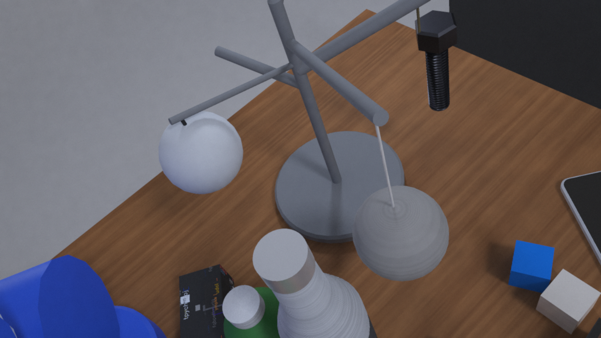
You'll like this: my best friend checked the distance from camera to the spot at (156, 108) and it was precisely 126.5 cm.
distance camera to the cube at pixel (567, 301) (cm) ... 28.5
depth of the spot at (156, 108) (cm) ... 126.5
